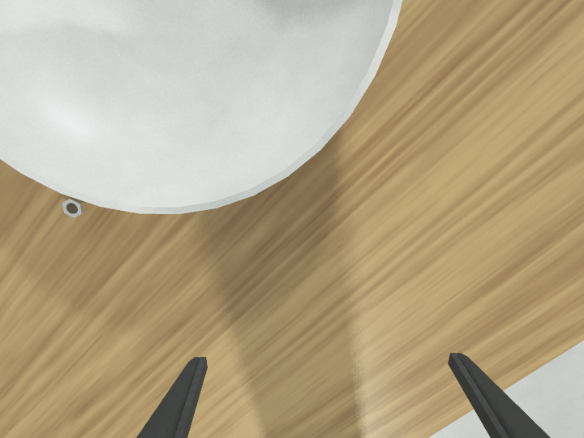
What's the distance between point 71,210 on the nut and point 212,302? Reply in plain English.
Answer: The segment joining point 71,210 on the nut and point 212,302 has a length of 95mm.
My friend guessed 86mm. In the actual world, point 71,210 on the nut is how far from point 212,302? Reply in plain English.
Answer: The Euclidean distance from point 71,210 on the nut to point 212,302 measures 95mm.
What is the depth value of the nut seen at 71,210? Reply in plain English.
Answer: The nut seen at 71,210 sits 185mm from the camera.
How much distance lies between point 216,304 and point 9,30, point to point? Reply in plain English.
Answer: Measured point to point, point 216,304 and point 9,30 are 167mm apart.
